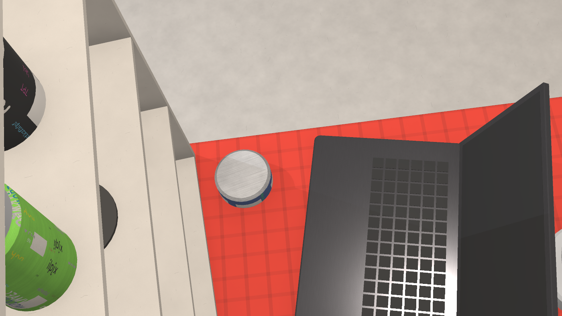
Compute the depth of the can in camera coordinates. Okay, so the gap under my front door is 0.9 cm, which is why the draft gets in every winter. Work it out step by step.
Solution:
Physical span ≈ 8.3 cm
Endpoints: (219, 191), (269, 166)
Span in pixels = √((269 - 219)² + (191 - 166)²) = 56 px
Focal length ≈ 710 px
Distance = focal length × physical span / span in pixels = 710 × 8.3 / 56 = 105.2 cm
